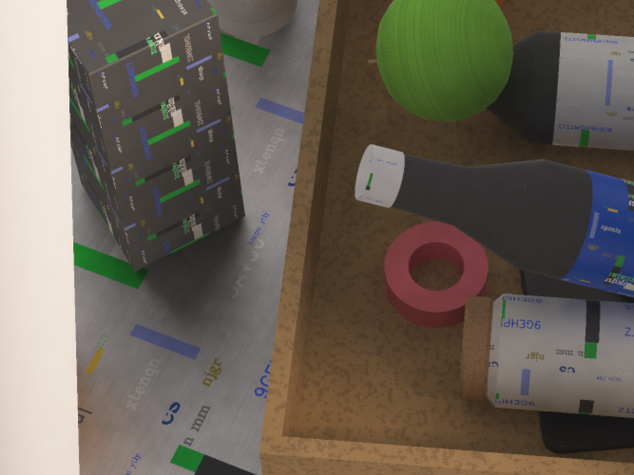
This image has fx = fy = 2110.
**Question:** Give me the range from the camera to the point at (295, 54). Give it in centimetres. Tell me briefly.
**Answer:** It's roughly 130.4 centimetres from the lens.

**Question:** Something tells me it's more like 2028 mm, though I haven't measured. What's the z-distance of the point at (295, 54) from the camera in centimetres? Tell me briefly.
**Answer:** Looks like 130.4 centimetres.

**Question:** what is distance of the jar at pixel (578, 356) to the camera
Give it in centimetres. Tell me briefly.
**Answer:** Its depth is about 112 centimetres.

